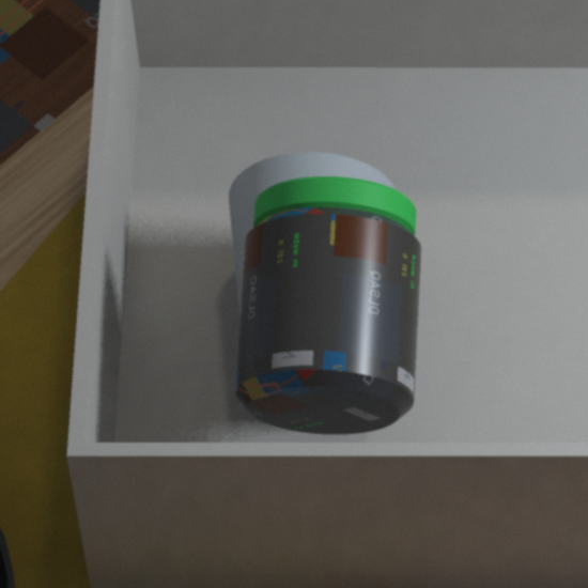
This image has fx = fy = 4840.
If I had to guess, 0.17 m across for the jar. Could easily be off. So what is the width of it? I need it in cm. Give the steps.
Distance from the camera: about 217.8 cm
Edge pixels: (242, 300), (418, 311)
Size in the image = sqrt((418 - 242)^2 + (311 - 300)^2) = 176 px
Actual size = distance from the camera * size in the image / focal length = 217.8 * 176 / 4840 = 7.9 cm
